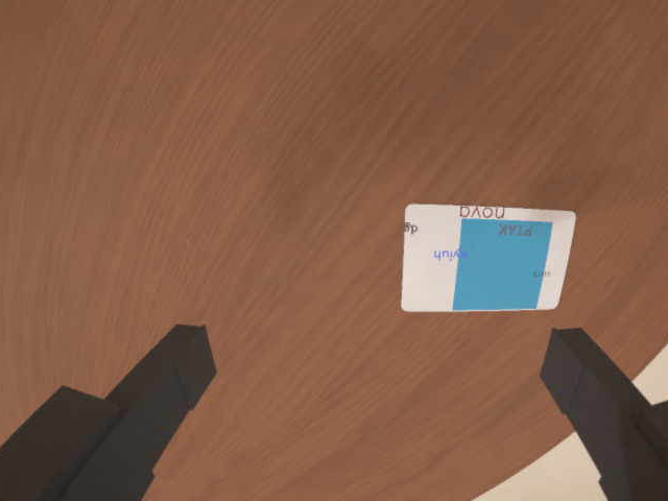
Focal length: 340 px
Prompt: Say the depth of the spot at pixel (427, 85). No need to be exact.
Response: 13 centimetres

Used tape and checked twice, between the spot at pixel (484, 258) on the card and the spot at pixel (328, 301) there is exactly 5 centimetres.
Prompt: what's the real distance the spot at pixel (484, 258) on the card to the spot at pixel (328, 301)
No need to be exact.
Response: 5 centimetres

